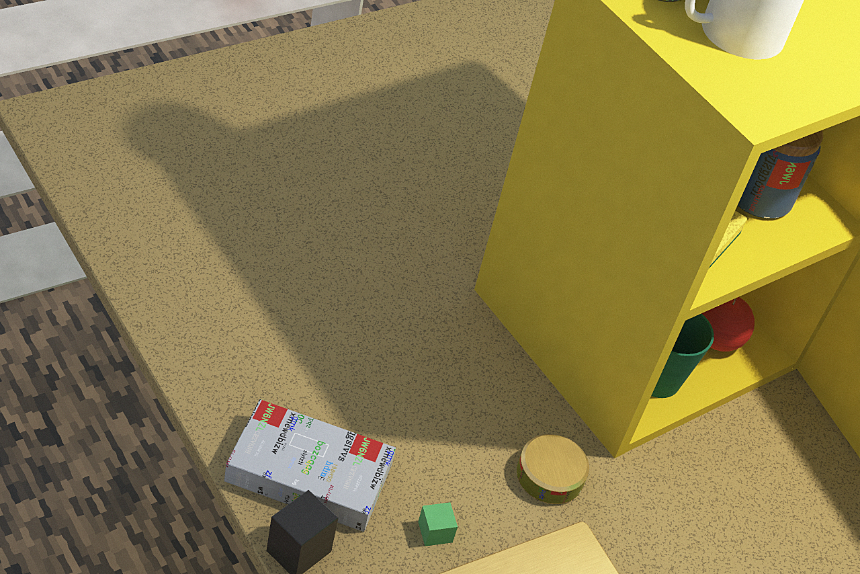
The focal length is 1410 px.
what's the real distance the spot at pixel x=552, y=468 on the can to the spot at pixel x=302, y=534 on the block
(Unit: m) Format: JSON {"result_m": 0.33}
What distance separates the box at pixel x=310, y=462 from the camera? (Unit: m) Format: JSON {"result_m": 1.65}
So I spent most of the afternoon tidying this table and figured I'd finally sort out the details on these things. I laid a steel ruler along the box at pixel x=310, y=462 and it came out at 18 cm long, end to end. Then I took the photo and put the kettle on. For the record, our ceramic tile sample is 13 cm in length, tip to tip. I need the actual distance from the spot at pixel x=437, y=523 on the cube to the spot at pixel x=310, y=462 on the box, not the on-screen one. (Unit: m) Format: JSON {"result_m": 0.17}
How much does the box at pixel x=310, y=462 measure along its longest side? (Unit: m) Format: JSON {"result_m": 0.18}
